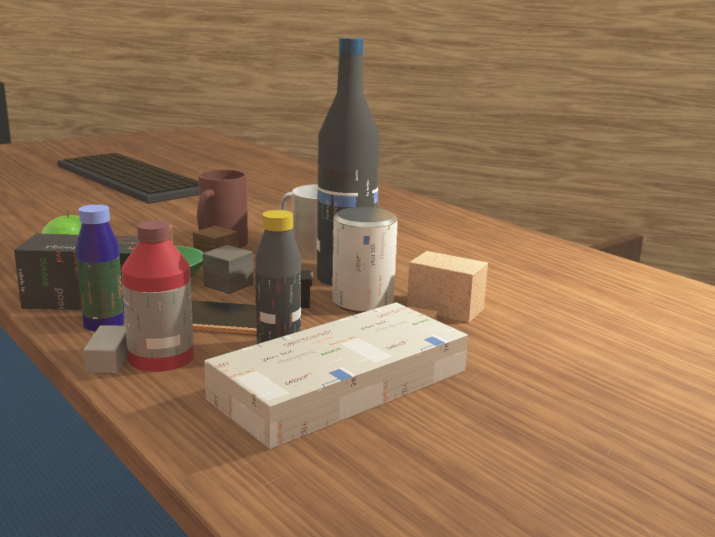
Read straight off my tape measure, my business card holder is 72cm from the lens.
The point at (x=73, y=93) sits 399cm from the camera.
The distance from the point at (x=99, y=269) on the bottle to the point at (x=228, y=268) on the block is 17cm.
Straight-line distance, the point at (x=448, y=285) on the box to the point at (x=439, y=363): 16cm.
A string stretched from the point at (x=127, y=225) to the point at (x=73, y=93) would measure 306cm.
